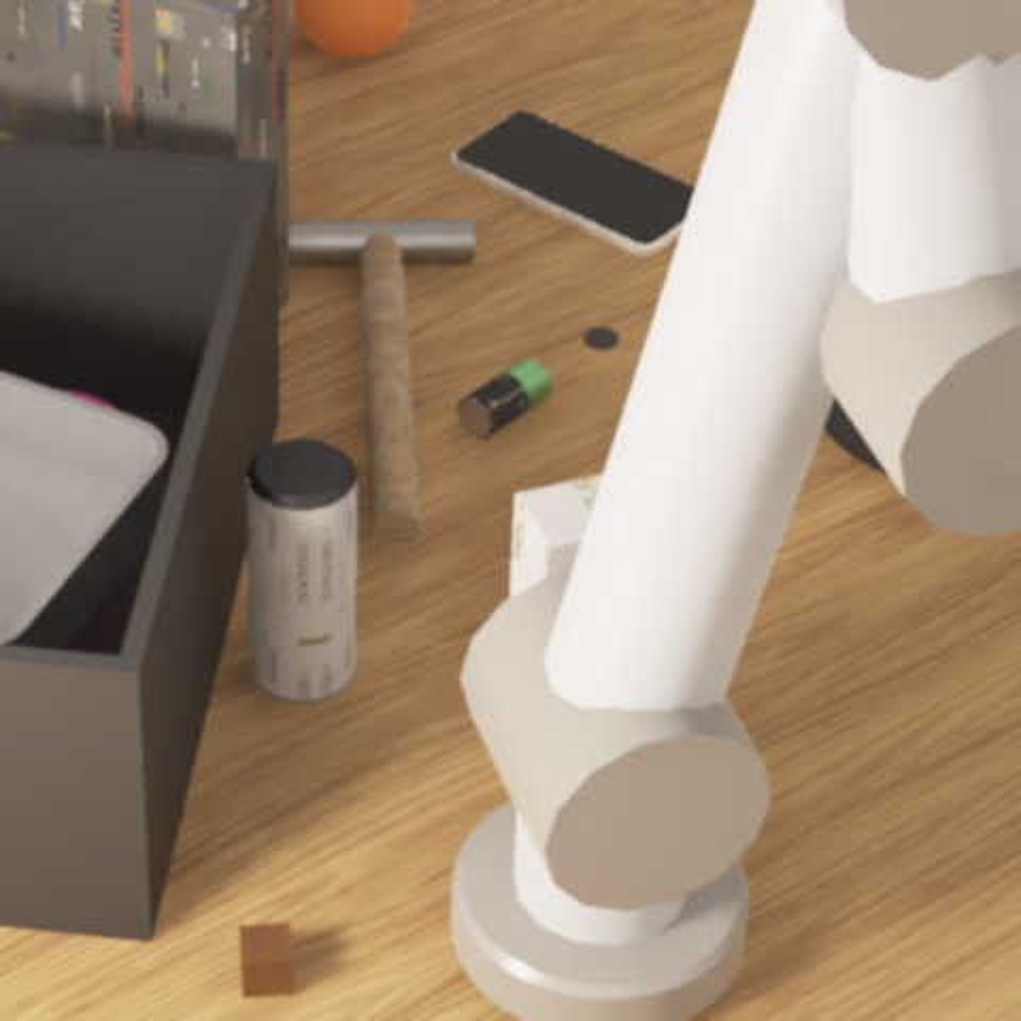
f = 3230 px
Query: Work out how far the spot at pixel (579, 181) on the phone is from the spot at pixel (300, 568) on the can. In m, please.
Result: 0.49 m
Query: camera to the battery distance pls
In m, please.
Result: 1.78 m
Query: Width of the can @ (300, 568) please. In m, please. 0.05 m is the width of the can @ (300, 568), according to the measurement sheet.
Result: 0.05 m
